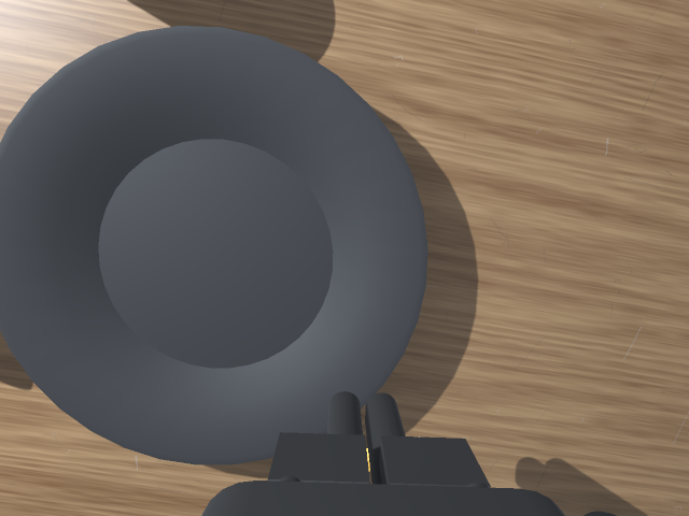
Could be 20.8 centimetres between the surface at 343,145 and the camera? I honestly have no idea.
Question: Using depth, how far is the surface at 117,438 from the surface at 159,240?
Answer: About 8.5 centimetres.

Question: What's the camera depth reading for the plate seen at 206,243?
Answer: About 17.2 centimetres.

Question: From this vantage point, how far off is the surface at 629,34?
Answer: About 16.9 centimetres.

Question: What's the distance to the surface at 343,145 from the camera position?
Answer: About 15.9 centimetres.

